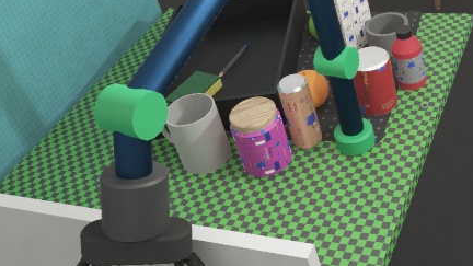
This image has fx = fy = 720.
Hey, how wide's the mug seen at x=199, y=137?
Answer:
0.09m
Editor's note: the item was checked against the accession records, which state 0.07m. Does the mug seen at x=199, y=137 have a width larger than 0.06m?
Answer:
yes
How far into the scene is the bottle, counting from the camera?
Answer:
1m
